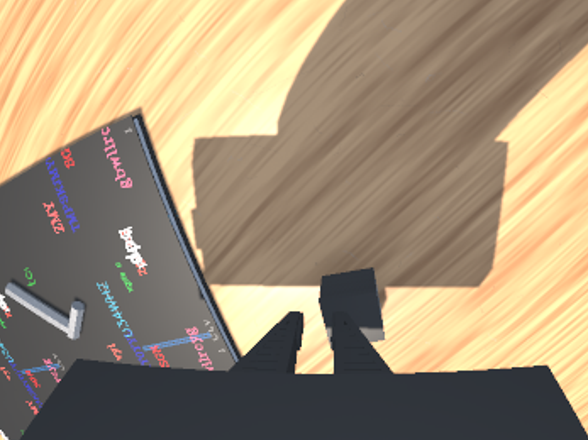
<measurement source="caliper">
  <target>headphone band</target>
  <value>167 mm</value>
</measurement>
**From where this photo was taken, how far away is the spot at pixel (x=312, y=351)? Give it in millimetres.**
roughly 199 mm

